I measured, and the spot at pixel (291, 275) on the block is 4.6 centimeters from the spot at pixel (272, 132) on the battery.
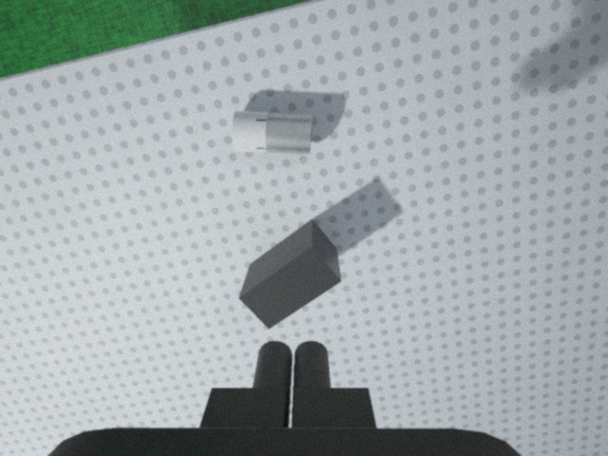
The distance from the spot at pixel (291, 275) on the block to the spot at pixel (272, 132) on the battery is 4.6 centimeters.
